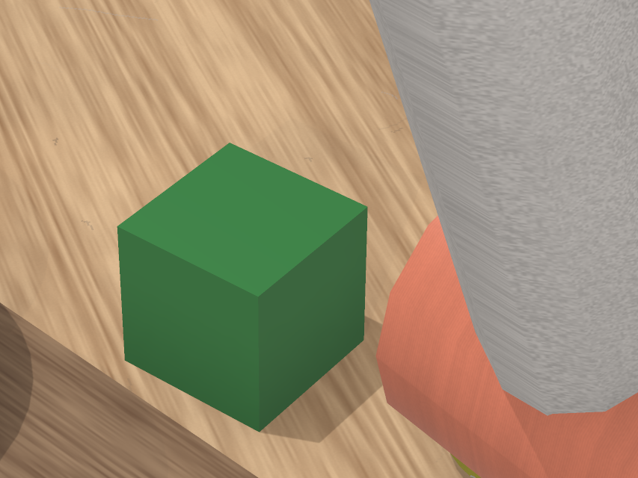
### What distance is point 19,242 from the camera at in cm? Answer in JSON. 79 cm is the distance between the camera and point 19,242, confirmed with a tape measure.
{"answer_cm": 79}

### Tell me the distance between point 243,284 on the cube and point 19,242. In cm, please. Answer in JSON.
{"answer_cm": 12.9}

